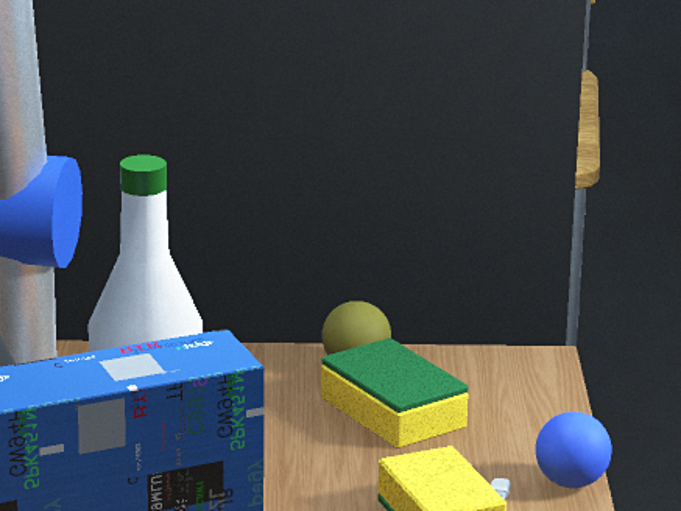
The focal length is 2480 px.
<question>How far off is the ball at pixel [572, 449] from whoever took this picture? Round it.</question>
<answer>1.8 metres</answer>
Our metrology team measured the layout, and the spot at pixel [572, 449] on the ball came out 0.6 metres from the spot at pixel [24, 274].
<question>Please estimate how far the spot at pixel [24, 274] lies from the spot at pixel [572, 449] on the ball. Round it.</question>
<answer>0.6 metres</answer>
